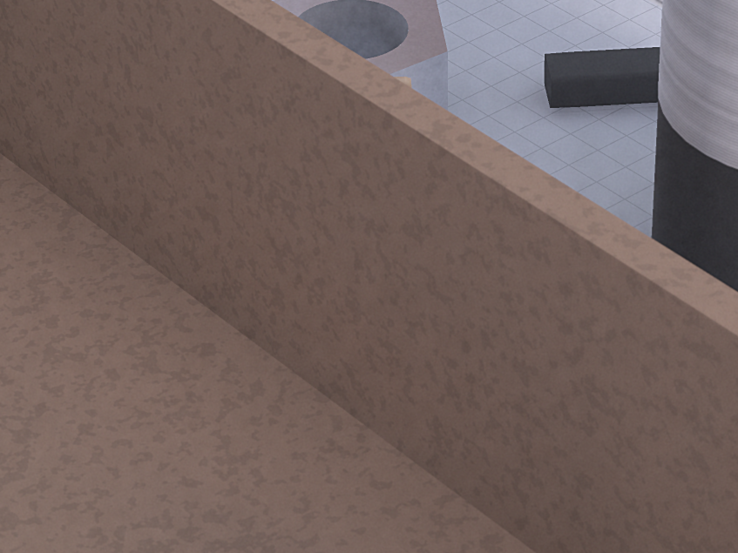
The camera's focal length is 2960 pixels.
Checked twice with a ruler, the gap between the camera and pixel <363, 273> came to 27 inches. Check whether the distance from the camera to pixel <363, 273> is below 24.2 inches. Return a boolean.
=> False
